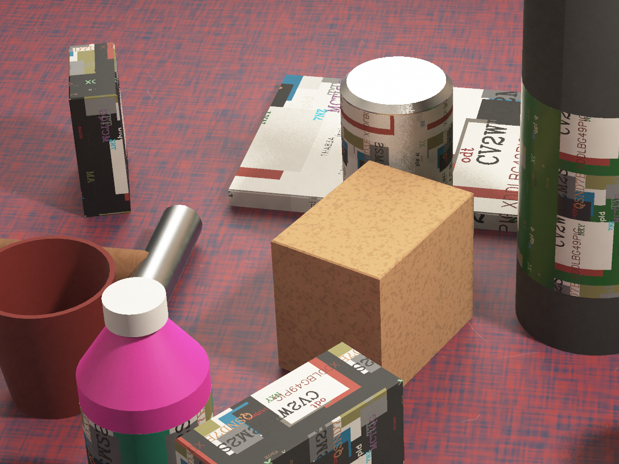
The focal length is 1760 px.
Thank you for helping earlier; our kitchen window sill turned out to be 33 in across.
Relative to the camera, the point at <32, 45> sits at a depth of 53 in.
